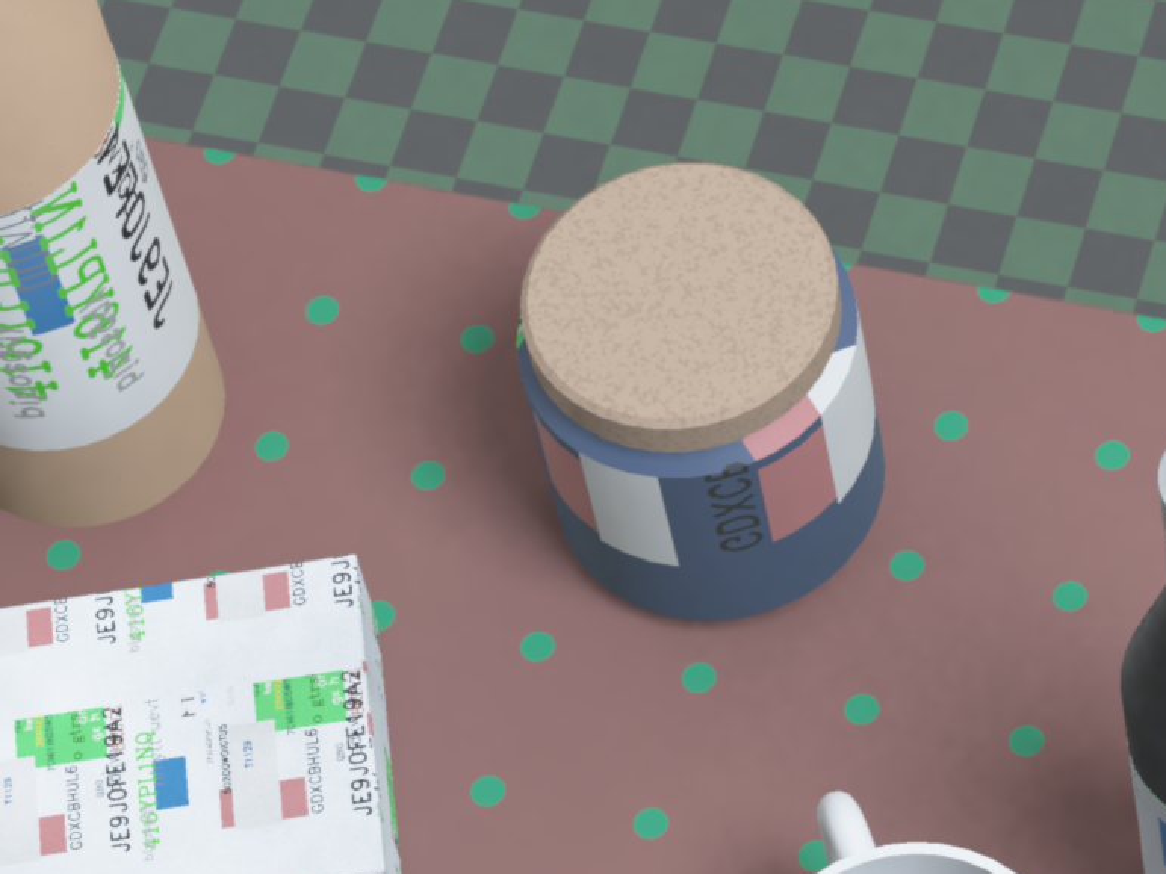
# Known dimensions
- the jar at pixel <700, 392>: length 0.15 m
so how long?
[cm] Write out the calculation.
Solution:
Actual size ≈ 15.0 cm (given)
Answer: 15.0 cm
